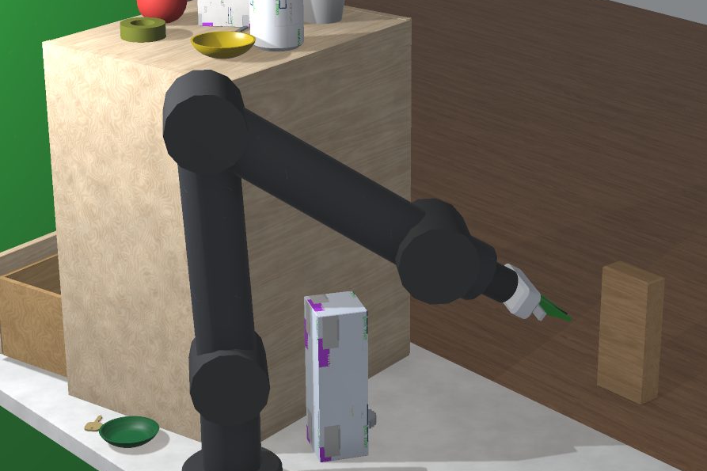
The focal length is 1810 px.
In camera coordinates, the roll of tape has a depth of 7.8 ft.
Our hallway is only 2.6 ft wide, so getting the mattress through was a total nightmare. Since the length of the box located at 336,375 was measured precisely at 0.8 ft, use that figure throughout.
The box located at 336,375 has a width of 0.3 ft.
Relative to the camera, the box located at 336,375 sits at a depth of 8.4 ft.
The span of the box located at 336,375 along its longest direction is 0.8 ft.
